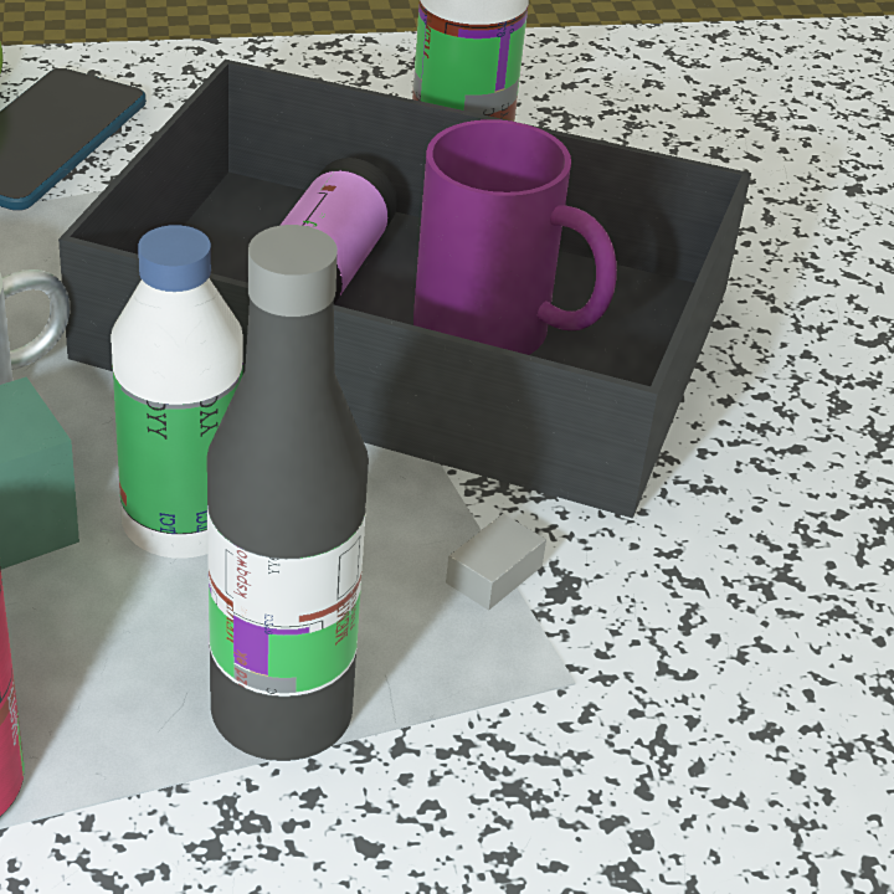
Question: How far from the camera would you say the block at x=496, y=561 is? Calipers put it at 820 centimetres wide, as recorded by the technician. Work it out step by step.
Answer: 820 centimetres can't be right, so I'll go by the picture.
Physical size ≈ 2.9 cm
Endpoints: (475, 535), (516, 586)
Apparent size = √((516 − 475)² + (586 − 535)²) = 65 px
Focal length ≈ 1790 px
Depth = focal length × physical size / apparent size = 1790 × 2.9 / 65 = 79.9 cm
